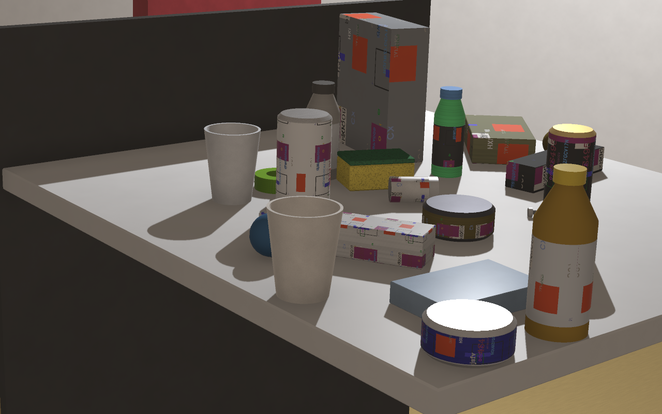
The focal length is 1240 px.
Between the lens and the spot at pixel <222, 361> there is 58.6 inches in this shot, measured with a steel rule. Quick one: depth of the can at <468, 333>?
The depth is 31.5 inches.

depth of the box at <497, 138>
It's 51.9 inches away.

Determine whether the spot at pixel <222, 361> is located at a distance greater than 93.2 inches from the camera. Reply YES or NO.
NO

